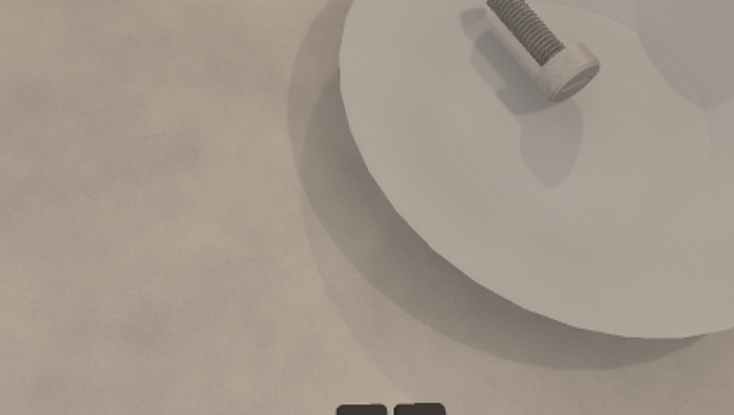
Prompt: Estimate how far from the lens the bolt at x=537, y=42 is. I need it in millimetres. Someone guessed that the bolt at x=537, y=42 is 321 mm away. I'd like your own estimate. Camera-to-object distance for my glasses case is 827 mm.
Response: 285 mm.

